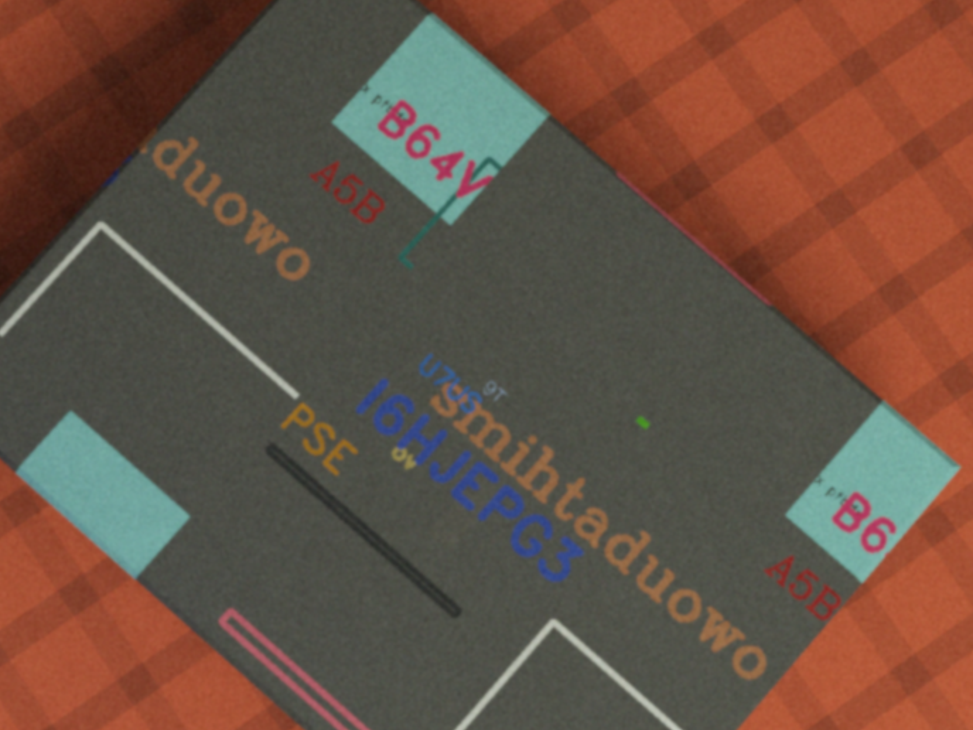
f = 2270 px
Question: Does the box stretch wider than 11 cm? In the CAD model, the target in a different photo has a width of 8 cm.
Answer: no

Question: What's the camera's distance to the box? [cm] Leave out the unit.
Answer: 25

